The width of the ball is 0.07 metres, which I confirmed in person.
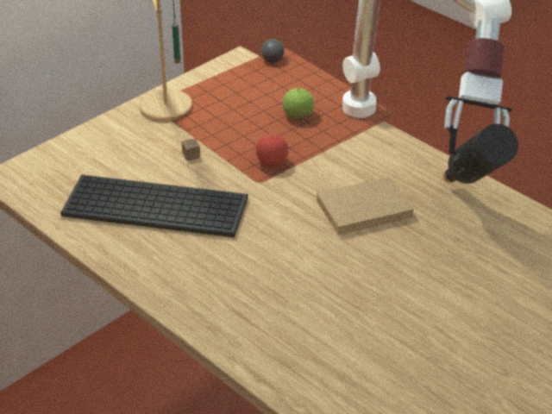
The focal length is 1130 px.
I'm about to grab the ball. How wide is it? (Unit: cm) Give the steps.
Physical size ≈ 7.0 cm (given)
So the width is 7.0 cm.
